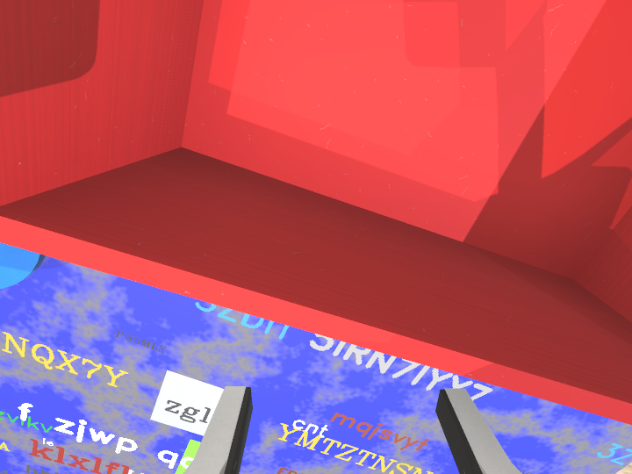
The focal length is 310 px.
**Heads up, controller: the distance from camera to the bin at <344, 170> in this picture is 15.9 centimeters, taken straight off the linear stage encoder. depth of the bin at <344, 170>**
15.9 centimeters.

